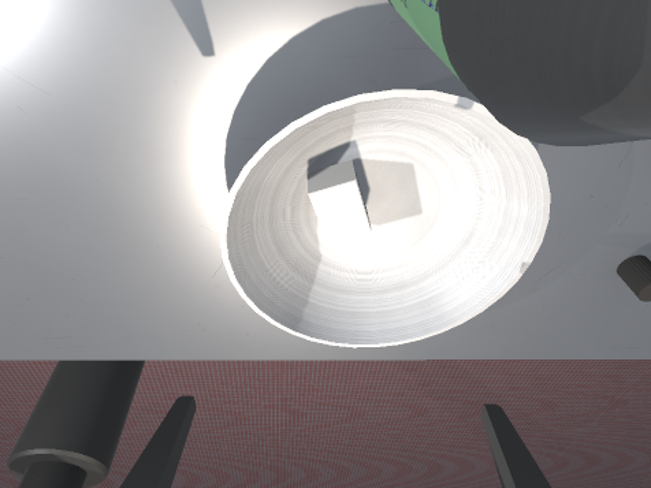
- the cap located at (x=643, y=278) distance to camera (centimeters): 26.4
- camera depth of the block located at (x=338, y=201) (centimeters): 20.2
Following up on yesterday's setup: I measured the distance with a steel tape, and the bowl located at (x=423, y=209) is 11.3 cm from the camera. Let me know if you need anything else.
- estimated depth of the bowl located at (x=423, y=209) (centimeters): 11.3
